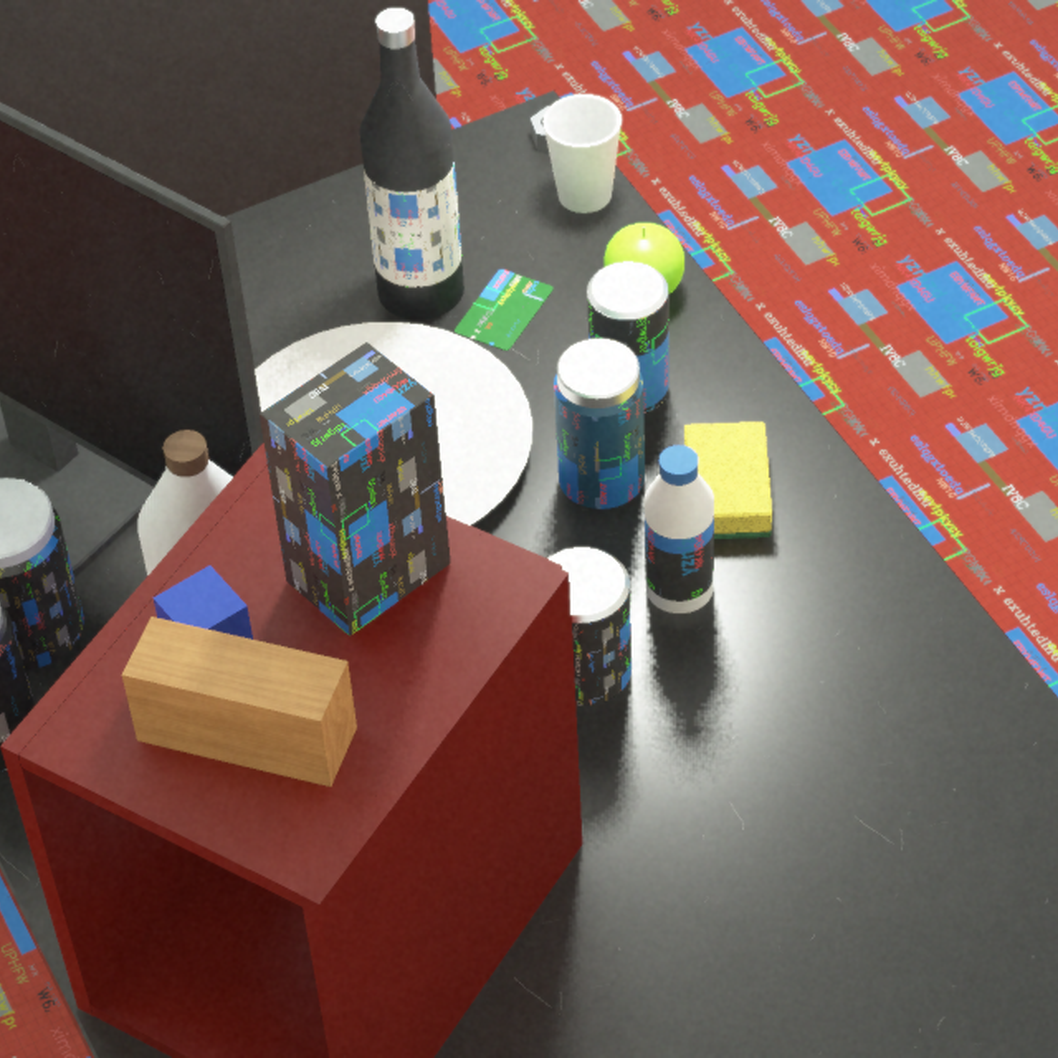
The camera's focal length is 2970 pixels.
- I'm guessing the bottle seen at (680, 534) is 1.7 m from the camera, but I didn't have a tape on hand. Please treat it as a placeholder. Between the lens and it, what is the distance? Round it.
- 2.3 m from the camera.
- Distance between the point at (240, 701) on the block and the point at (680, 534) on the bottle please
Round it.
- ~0.5 m
